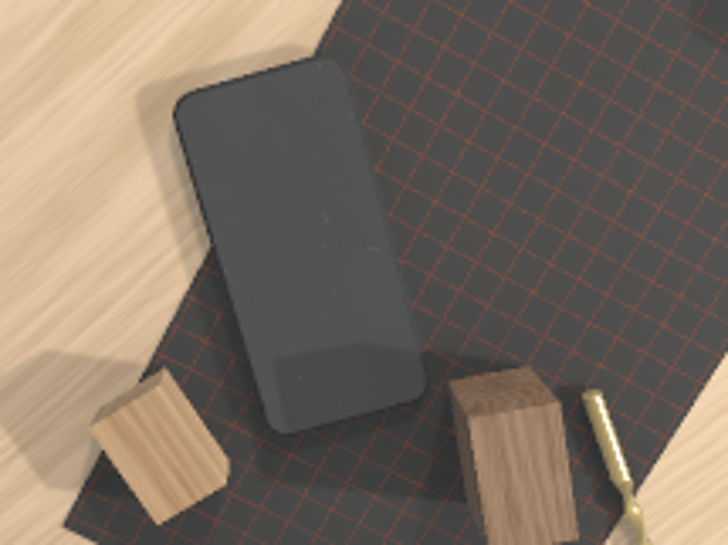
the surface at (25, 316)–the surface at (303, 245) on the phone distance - 11.6 cm
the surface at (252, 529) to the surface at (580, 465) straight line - 14.1 cm
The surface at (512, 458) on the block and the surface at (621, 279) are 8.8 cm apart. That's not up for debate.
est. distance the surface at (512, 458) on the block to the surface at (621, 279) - 8.8 cm
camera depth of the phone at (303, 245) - 38.5 cm
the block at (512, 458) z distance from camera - 37.1 cm
